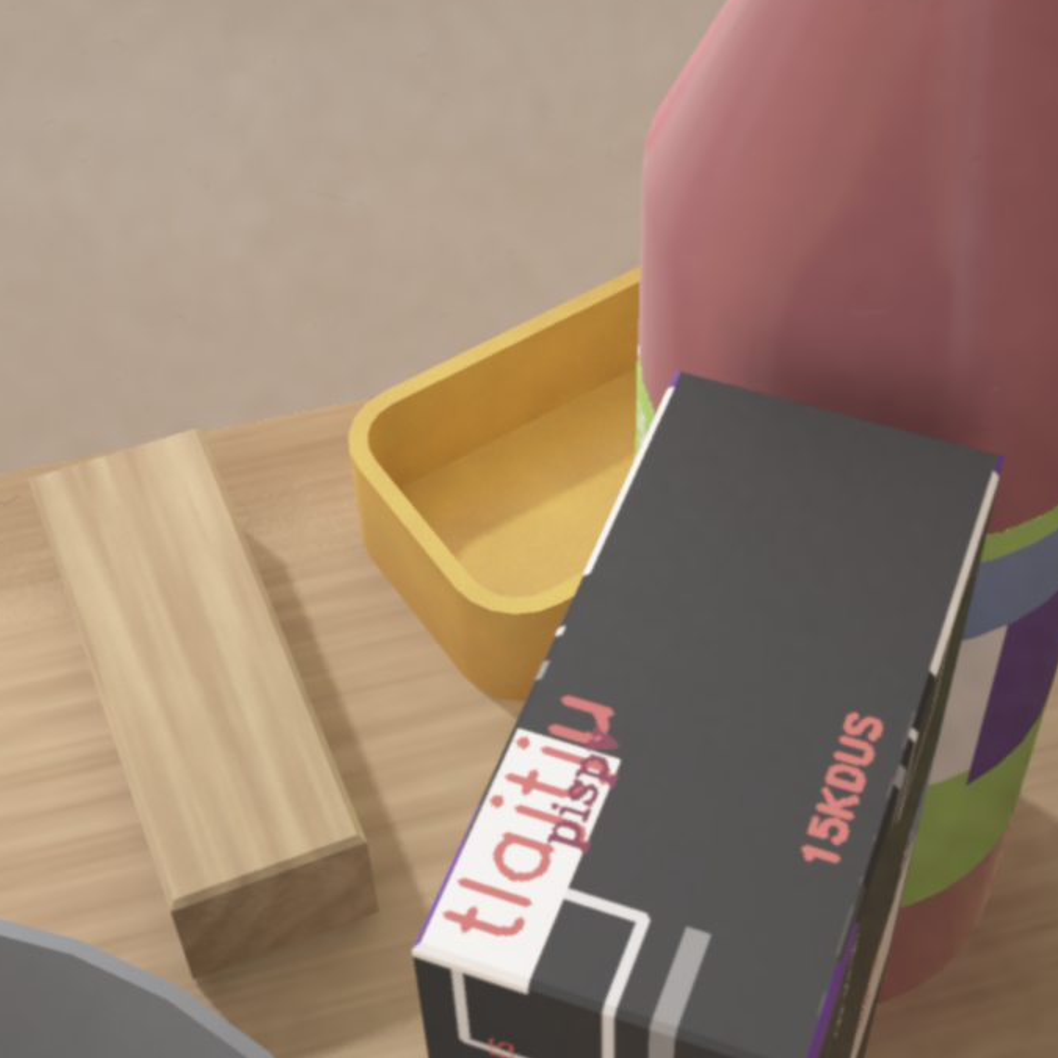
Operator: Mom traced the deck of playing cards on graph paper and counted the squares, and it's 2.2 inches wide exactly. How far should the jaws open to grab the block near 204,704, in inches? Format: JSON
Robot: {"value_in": 1.5}
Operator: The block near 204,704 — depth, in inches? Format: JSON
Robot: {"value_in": 16.7}
